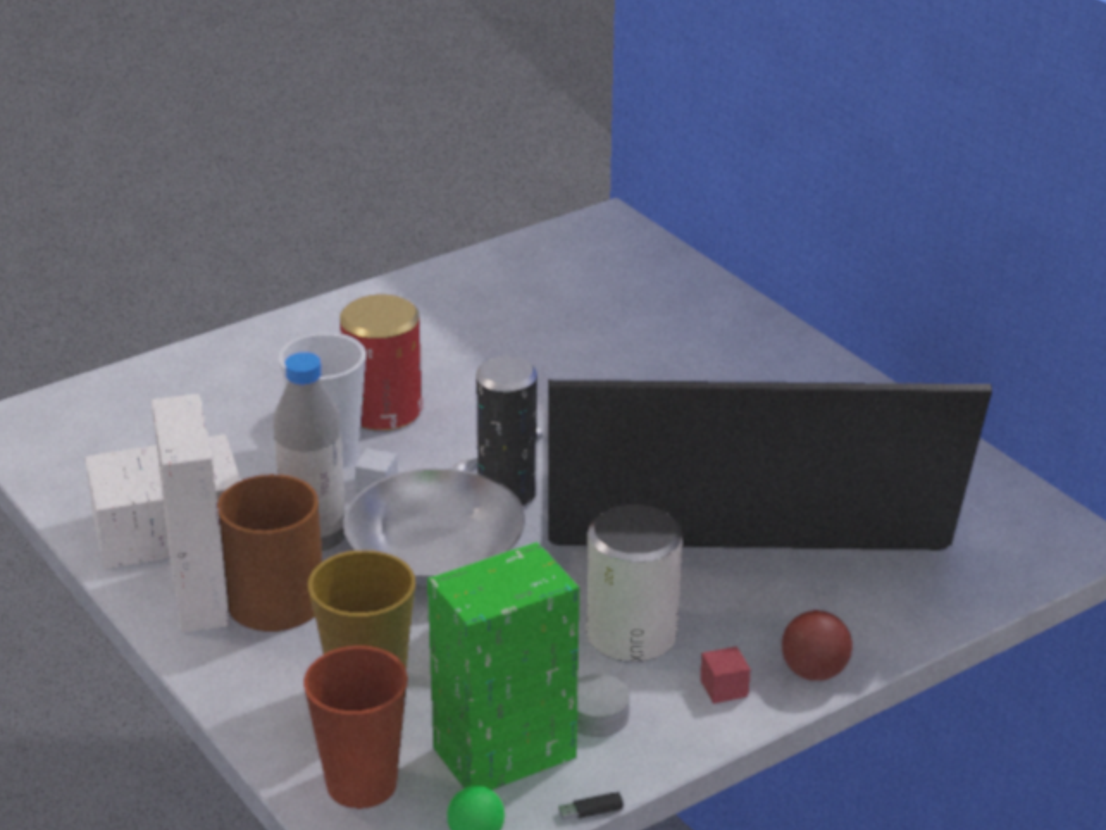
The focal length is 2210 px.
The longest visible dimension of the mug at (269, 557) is 0.13 meters.
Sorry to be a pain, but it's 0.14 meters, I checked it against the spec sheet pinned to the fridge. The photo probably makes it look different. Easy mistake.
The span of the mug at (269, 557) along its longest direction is 0.14 meters.
